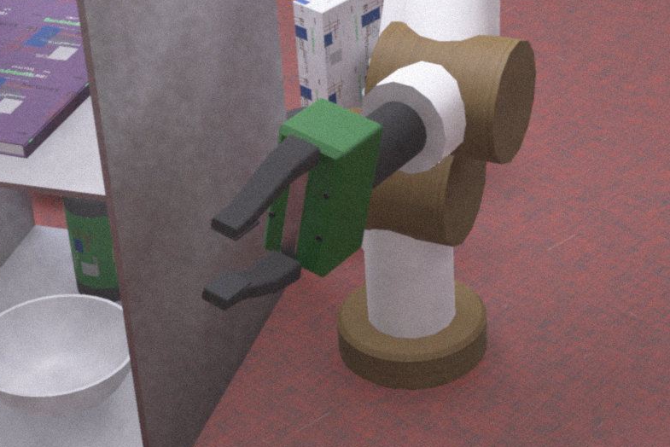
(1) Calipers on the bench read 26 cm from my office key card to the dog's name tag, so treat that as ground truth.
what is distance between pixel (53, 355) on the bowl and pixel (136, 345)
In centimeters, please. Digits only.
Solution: 24
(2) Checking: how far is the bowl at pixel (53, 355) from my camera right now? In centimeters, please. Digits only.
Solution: 154
